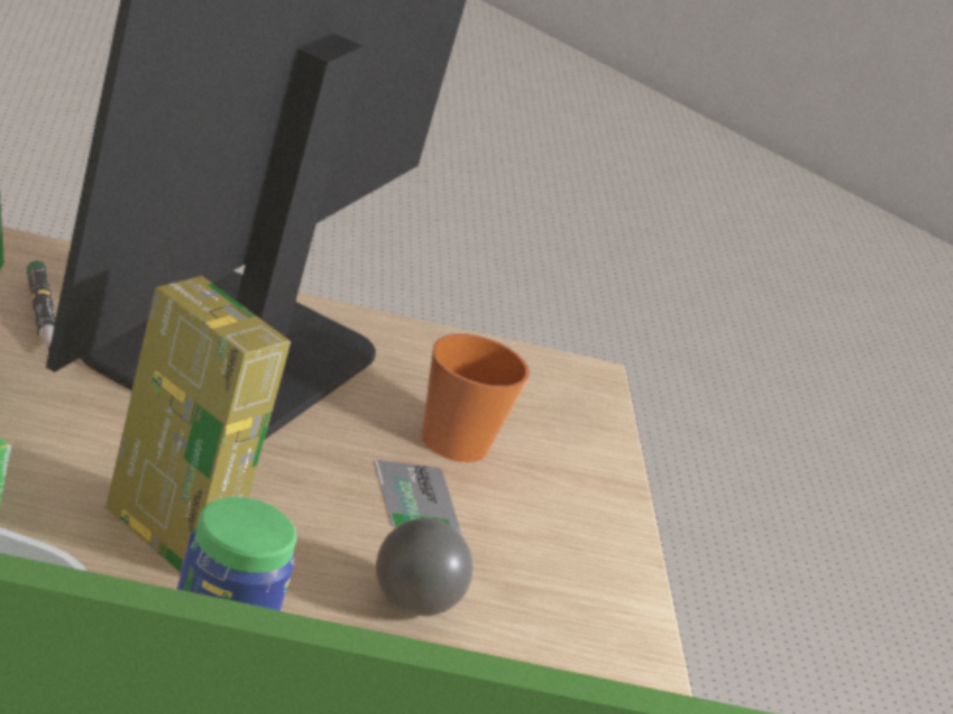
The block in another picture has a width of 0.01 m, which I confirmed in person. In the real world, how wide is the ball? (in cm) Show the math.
Distance from the camera: about 139.7 cm
Edge pixels: (376, 566), (471, 566)
Span in pixels = 471 - 376 = 95 px
Focal length: about 2070 px
True span = distance from the camera * span in pixels / focal length = 139.7 * 95 / 2070 = 6.4 cm
